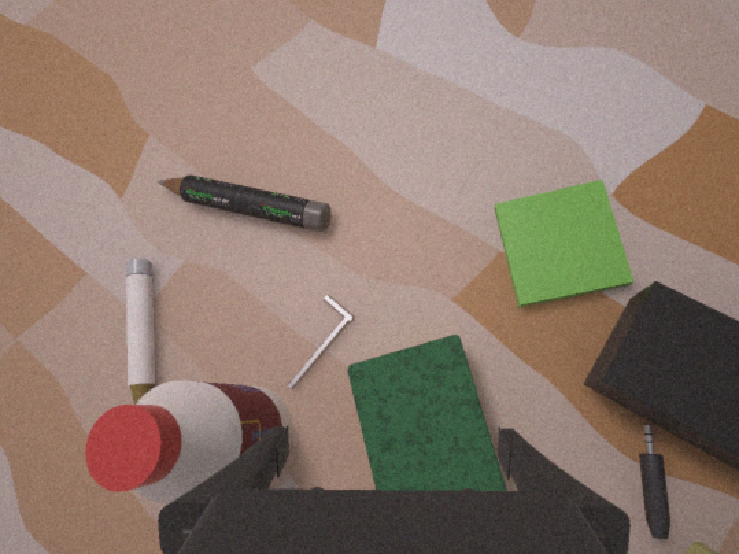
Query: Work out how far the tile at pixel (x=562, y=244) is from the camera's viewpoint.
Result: Approximately 0.259m.
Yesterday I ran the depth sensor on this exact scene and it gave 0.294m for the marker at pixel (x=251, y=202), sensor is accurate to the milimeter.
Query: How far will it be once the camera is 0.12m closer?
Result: Going by the figure you gave, it's 0.174m.
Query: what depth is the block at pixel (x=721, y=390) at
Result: The camera is 0.199m from the block at pixel (x=721, y=390).
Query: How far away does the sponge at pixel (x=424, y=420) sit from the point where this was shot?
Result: That's 0.23m.
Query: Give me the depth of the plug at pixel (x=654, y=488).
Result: It's 0.22m away.
